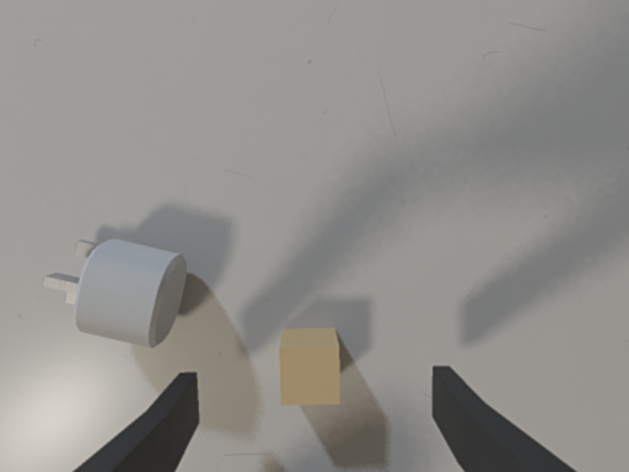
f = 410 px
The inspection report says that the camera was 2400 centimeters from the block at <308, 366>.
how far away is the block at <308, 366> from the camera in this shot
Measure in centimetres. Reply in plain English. I think there's been a mix-up: it looks like 17.1 centimeters, not 2400 centimeters.
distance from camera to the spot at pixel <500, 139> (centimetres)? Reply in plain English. Its depth is about 18.9 centimeters.
